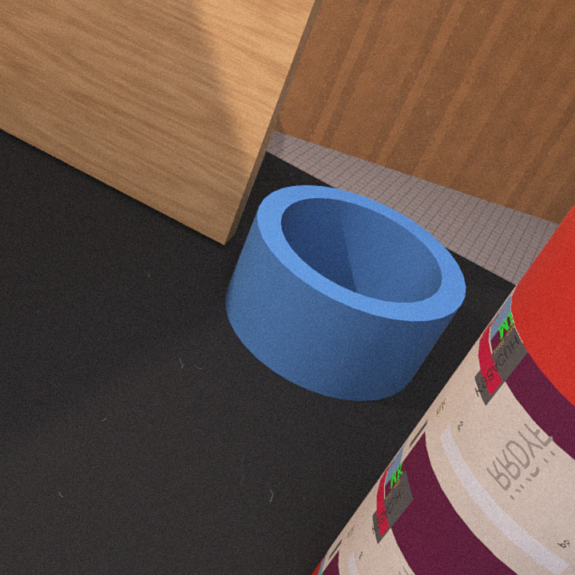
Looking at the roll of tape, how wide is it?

0.091 m

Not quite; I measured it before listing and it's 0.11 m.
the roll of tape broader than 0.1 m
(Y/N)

Y

